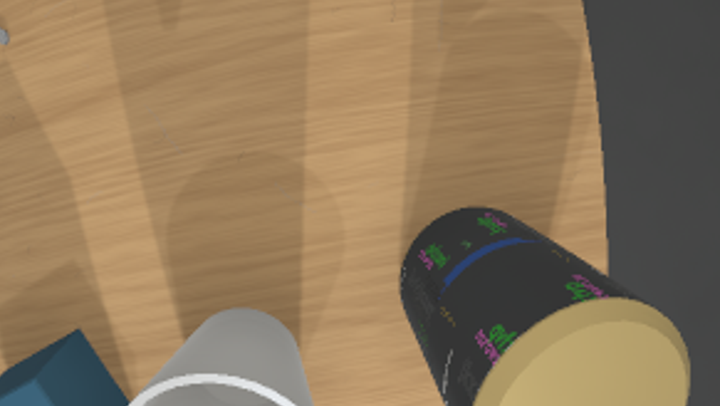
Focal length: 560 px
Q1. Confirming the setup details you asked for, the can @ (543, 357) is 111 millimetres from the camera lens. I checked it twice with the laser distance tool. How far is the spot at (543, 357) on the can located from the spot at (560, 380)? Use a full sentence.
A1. The segment joining the spot at (543, 357) on the can and the spot at (560, 380) has a length of 8 millimetres.

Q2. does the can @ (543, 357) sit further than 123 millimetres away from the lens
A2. No

